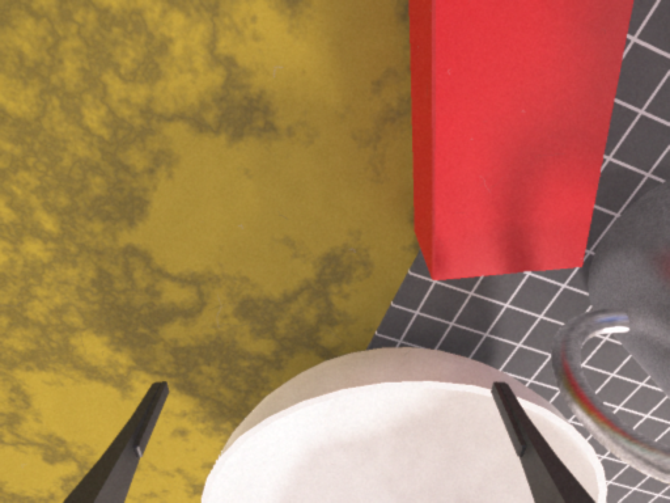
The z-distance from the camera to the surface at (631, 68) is 6 inches.
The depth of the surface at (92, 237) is 7 inches.
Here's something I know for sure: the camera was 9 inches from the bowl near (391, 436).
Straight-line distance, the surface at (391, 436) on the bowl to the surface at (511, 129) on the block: 7 inches.
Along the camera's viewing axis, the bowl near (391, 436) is 9 inches out.
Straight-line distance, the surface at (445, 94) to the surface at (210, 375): 7 inches.
